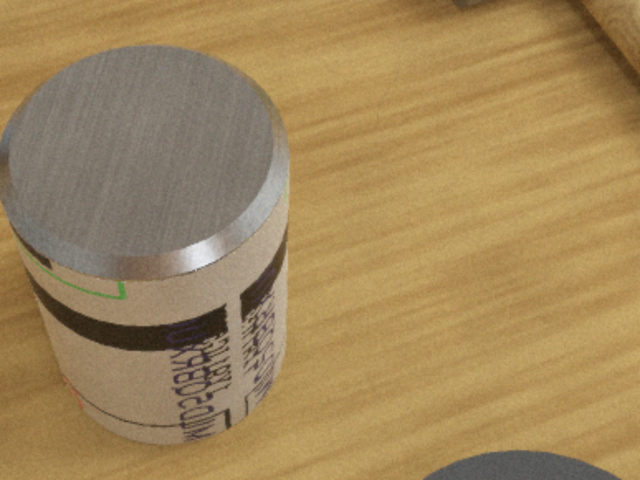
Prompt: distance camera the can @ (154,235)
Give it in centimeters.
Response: approx. 26.6 cm

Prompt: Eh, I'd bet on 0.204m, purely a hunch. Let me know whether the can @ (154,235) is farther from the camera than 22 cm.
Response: yes

